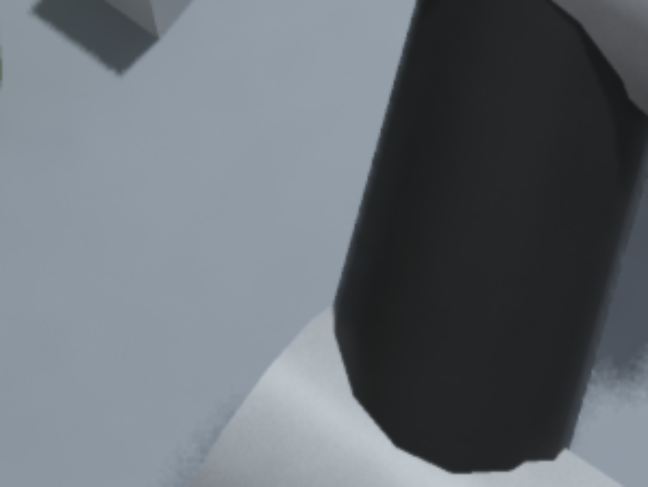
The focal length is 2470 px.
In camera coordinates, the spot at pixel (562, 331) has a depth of 19 in.
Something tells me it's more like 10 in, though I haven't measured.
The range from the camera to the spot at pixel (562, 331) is 19 in.
